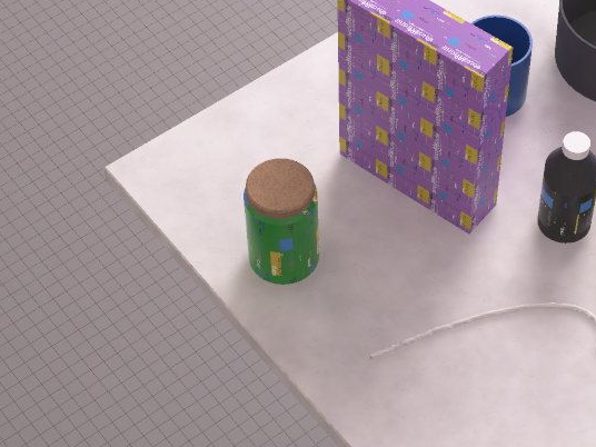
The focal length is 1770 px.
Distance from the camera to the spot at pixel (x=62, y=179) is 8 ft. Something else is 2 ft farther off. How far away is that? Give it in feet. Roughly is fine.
10 ft
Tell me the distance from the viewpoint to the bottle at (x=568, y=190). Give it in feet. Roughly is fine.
5 ft
